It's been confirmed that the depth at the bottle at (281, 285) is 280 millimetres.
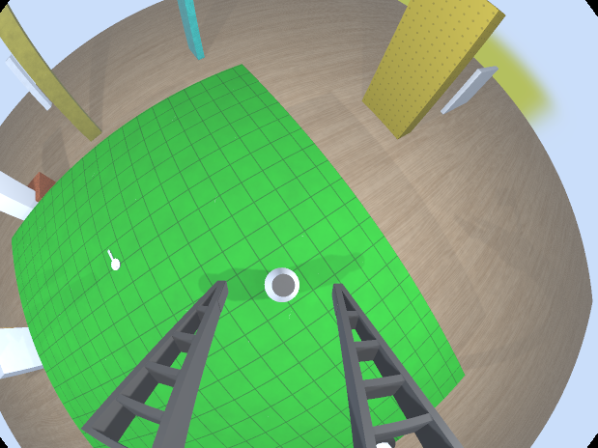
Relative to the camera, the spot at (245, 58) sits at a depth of 1499 millimetres.
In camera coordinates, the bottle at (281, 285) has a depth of 280 millimetres.
